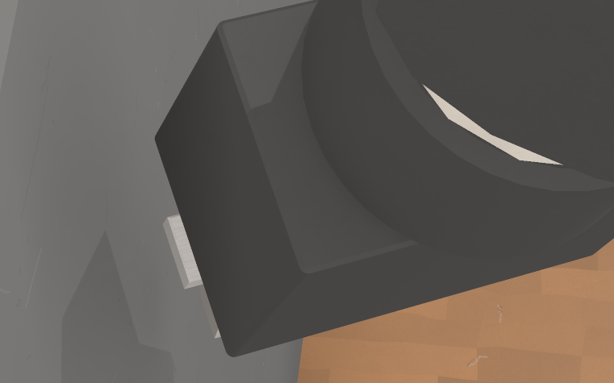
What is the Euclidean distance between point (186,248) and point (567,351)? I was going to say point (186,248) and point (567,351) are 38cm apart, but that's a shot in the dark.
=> 29.7cm
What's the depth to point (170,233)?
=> 47.6cm
